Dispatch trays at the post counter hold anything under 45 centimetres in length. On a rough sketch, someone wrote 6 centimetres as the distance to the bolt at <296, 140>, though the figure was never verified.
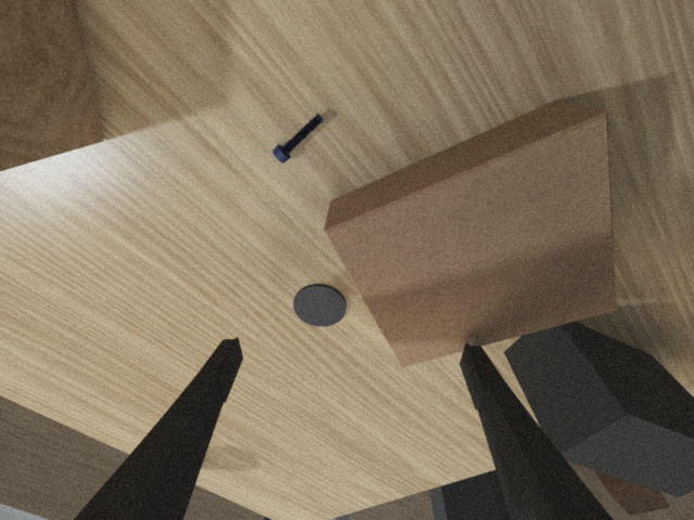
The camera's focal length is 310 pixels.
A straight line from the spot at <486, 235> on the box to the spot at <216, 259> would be 11 centimetres long.
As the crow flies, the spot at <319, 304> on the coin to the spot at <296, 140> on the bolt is 7 centimetres.
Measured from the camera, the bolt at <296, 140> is 10 centimetres away.
